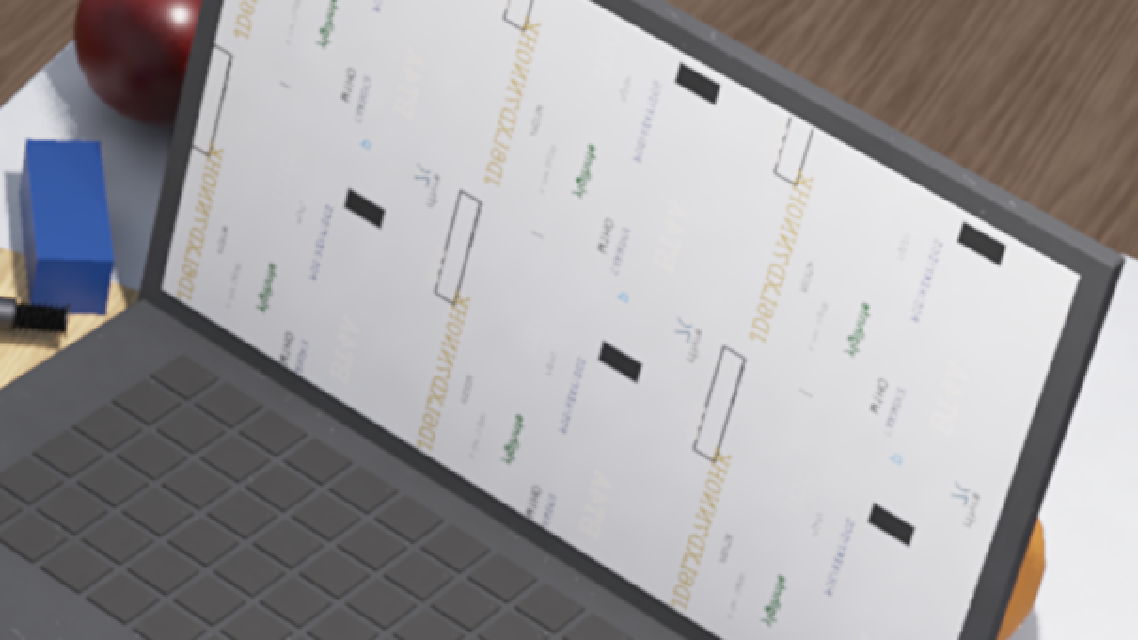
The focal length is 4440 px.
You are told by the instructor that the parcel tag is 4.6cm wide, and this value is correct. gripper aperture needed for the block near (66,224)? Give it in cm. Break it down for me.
Distance ≈ 149.4 cm
Opposite edges: (22, 231), (108, 223)
Span in pixels = sqrt((108 - 22)^2 + (231 - 223)^2) = 86 px
Physical span = distance * span in pixels / focal length = 149.4 * 86 / 4440 = 2.9 cm
